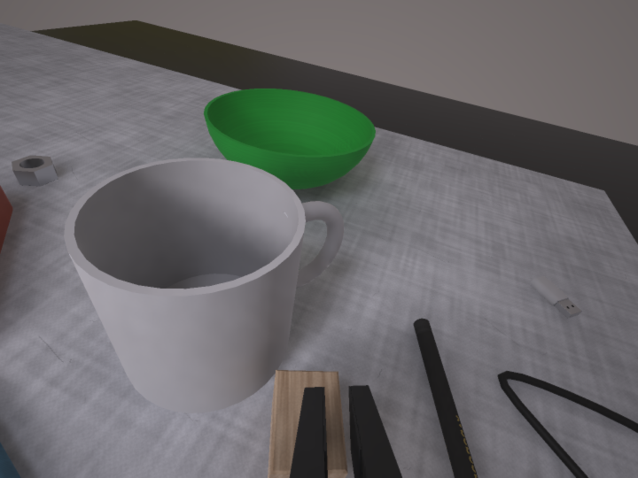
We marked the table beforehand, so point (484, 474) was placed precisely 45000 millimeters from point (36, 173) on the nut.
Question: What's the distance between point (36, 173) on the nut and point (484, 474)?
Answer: That 45000 millimeters doesn't fit this picture. I'd estimate 360 millimeters.

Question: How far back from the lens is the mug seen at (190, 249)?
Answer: roughly 201 millimeters

